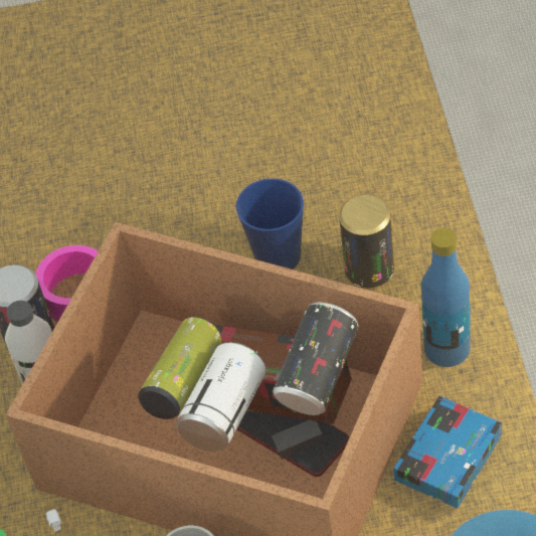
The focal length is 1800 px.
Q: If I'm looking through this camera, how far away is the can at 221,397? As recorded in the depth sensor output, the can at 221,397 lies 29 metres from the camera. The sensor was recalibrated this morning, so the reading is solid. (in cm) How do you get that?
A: 29 metres can't be right, so I'll go by the picture.
Real size ≈ 13.4 cm
Edges: (195, 446), (247, 347)
Apparent size = √((247 - 195)² + (446 - 347)²) = 112 px
Distance = focal length × real size / apparent size = 1800 × 13.4 / 112 = 215.4 cm
